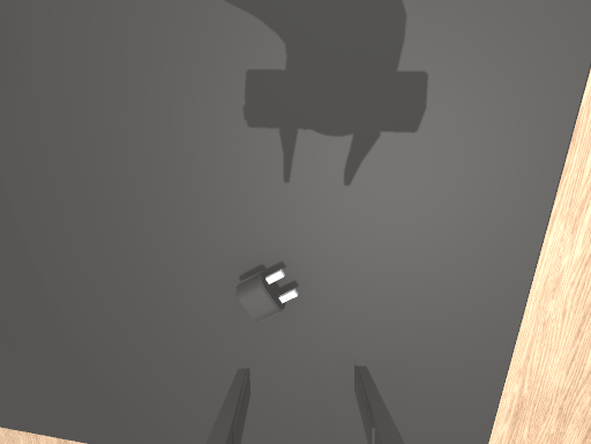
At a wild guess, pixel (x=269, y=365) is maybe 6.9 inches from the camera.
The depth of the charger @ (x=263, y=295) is 13.4 inches.
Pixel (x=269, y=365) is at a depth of 15.7 inches.
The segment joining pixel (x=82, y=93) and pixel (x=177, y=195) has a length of 4.6 inches.
